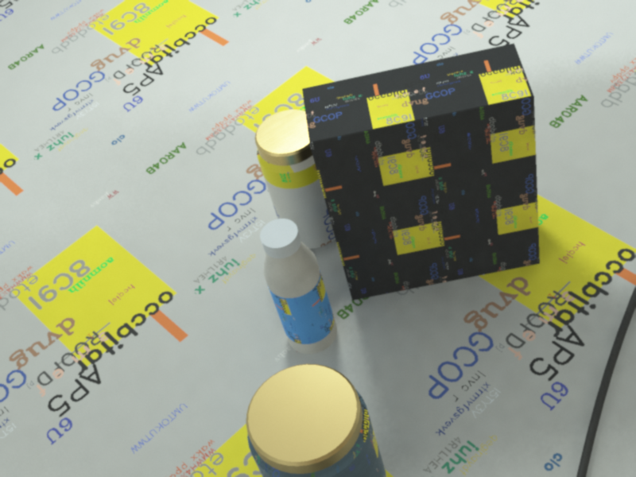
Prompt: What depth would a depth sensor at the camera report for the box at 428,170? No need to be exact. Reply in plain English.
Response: Around 77 cm.

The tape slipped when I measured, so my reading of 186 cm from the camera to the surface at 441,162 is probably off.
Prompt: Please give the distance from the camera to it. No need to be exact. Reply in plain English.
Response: Its depth is about 77 cm.

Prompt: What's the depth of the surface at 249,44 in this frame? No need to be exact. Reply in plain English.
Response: It's about 116 cm away.

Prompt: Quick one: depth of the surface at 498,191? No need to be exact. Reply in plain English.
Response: I'd say 80 cm.

